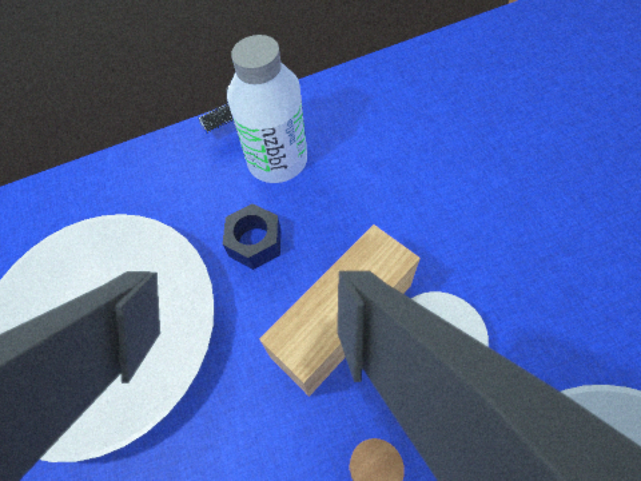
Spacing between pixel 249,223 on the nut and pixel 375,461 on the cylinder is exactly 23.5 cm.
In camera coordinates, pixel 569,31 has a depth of 55.3 cm.
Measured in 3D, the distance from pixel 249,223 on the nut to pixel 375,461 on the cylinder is 23.5 cm.
